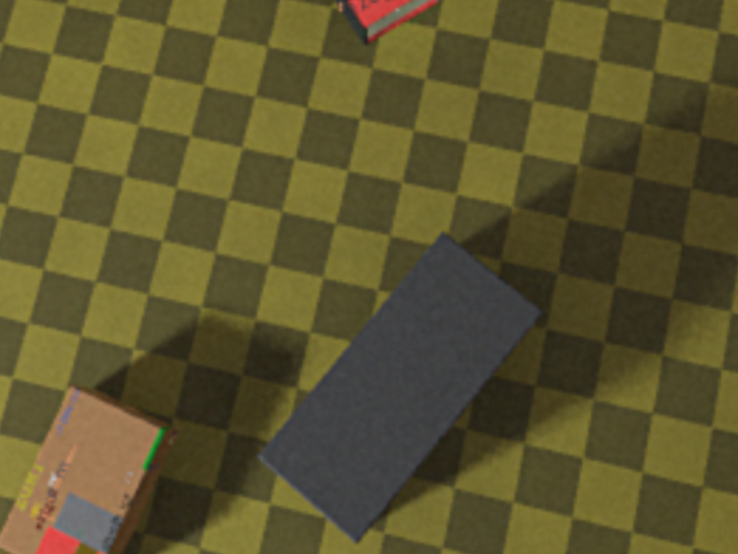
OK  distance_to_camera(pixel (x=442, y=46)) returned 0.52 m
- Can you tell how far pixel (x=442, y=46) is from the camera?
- The stated value is 0.52 m.
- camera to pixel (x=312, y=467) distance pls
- The depth is 0.43 m.
